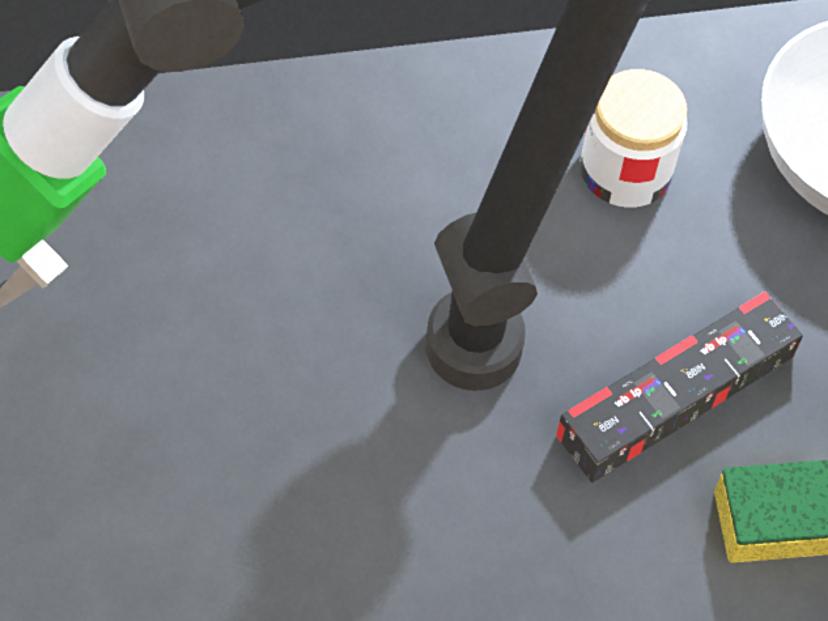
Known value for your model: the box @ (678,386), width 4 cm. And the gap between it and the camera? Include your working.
Actual size = 4.0 cm (given)
Edges: (660, 355), (698, 415)
Size in the image = √((698 - 660)² + (415 - 355)²) = 71 px
Focal length ≈ 1820 px
Distance = focal length · actual size / size in the image = 1820 · 4.0 / 71 = 102.5 cm
